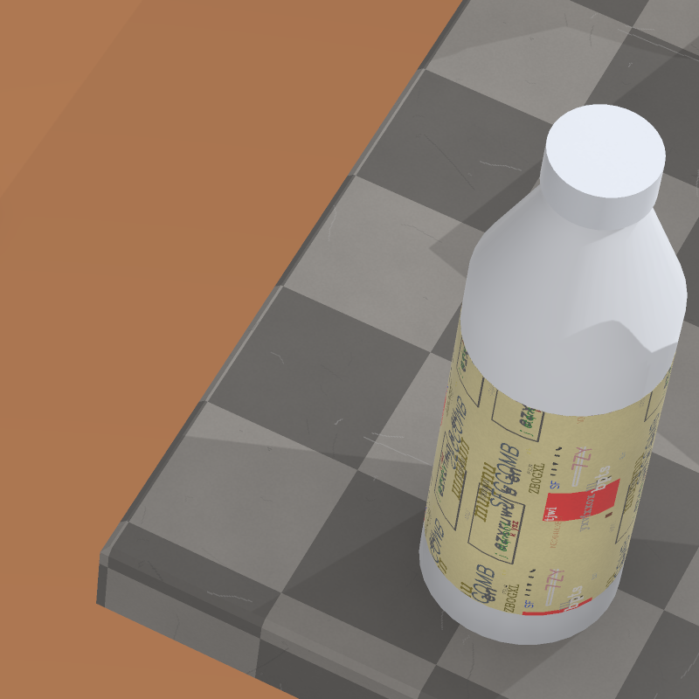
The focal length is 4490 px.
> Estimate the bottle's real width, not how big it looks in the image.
About 56 mm across.
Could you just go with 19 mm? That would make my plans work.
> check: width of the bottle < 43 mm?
Nope.
